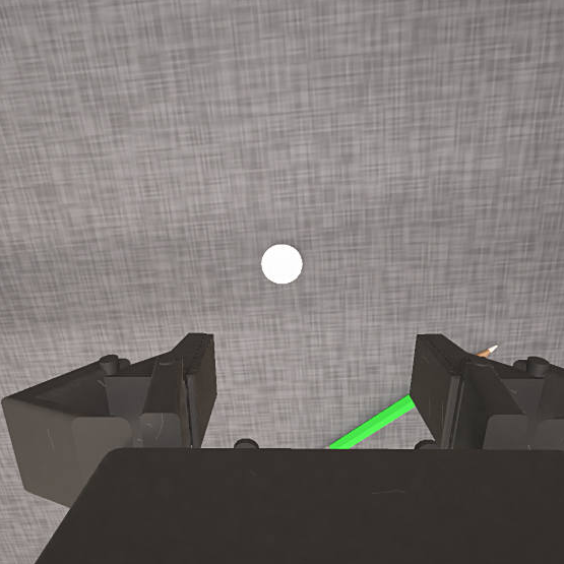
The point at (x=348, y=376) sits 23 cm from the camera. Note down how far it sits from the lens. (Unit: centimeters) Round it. 23 cm.
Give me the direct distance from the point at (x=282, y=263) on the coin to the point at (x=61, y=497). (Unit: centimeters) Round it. 15 cm.
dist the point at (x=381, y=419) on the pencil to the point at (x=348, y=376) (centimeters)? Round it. 4 cm.
